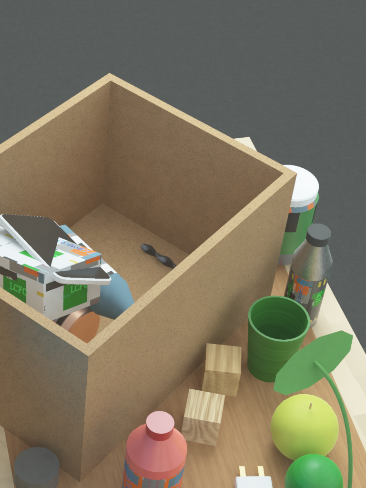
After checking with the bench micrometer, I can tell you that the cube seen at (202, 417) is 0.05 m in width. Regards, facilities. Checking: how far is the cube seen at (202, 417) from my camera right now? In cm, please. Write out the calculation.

Real size ~ 5.0 cm (given)
Endpoints: (184, 413), (221, 420)
Size in the image = sqrt((221 - 184)**2 + (420 - 413)**2) = 38 px
Focal length ~ 1170 px
Depth = focal length * real size / size in the image = 1170 * 5.0 / 38 = 153.9 cm
